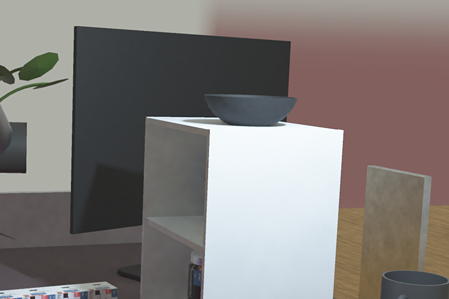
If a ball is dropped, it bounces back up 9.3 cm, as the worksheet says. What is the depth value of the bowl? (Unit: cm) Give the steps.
Physical span ~ 10.4 cm
Edges: (210, 109), (289, 112)
Apparent span = sqrt((289 - 210)**2 + (112 - 109)**2) = 79 px
Focal length ~ 890 px
Depth = focal length * physical span / apparent span = 890 * 10.4 / 79 = 117.2 cm
